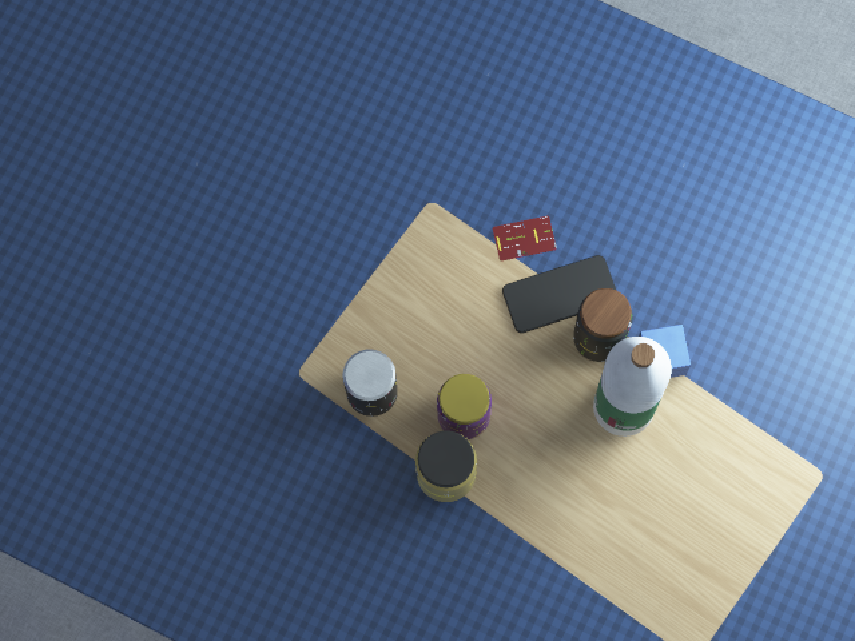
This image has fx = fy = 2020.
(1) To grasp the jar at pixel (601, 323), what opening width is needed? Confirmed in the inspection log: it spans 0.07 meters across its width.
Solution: 0.07 meters.
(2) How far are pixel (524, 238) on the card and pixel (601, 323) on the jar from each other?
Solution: 0.23 meters.
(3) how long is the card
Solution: 0.08 meters.
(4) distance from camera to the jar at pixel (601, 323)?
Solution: 2.72 meters.
